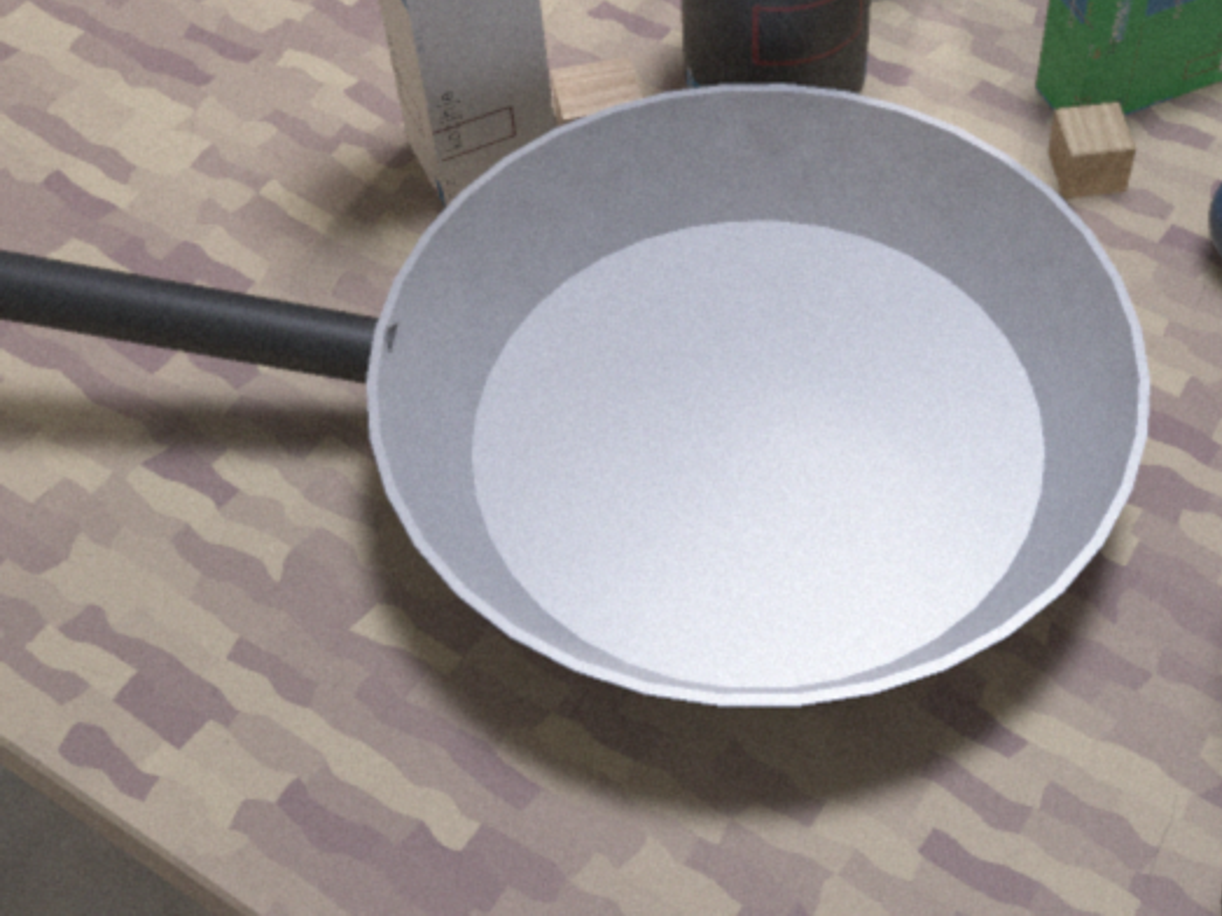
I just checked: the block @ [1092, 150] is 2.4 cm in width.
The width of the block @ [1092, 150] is 2.4 cm.
